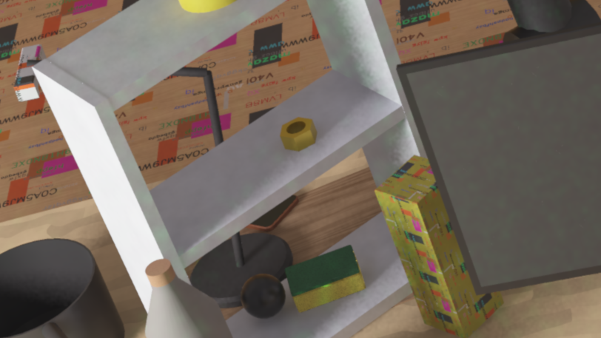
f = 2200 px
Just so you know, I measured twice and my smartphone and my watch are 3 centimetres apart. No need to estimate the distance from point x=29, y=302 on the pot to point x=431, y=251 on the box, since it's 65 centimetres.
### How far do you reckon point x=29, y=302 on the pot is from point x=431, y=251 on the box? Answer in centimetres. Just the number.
65

